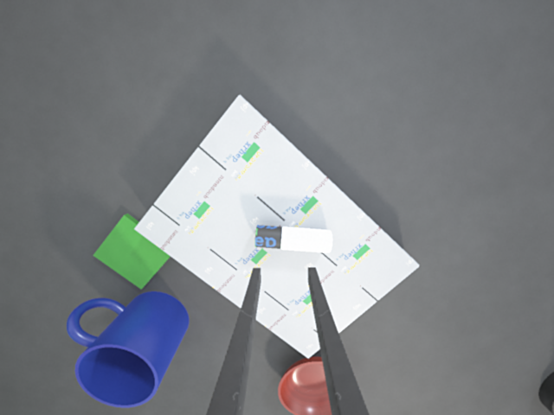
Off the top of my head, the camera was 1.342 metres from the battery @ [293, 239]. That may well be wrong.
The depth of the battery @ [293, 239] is 0.208 metres.
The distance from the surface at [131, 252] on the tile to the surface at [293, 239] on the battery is 0.191 metres.
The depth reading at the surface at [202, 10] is 0.205 metres.
